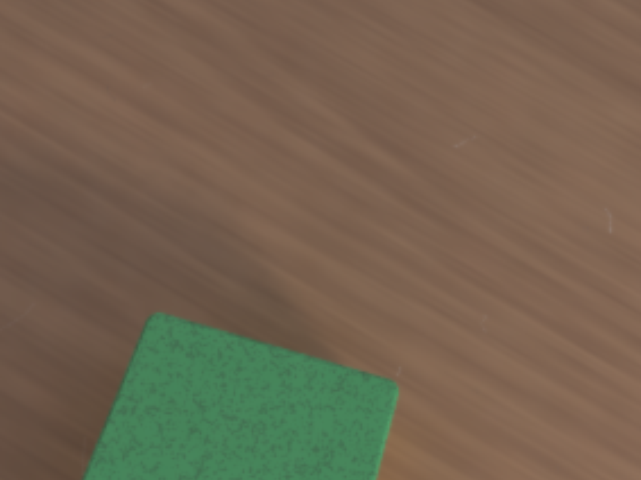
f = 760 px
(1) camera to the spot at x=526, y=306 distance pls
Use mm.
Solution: 242 millimetres
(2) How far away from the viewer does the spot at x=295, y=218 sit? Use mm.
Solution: 250 millimetres
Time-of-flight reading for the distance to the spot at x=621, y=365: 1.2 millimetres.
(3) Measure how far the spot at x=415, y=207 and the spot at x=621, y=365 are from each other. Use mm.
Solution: 86 millimetres
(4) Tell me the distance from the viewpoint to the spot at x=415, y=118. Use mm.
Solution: 268 millimetres
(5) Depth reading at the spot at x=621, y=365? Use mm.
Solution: That 1.2 millimetres doesn't fit this picture. I'd estimate 235 millimetres.
